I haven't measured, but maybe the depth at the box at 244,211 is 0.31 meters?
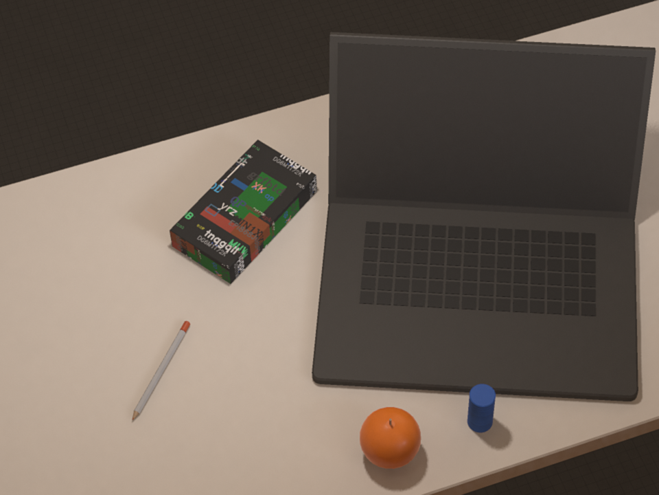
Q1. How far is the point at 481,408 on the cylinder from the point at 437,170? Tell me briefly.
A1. Straight line: 0.31 meters.

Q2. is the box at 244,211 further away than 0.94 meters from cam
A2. yes

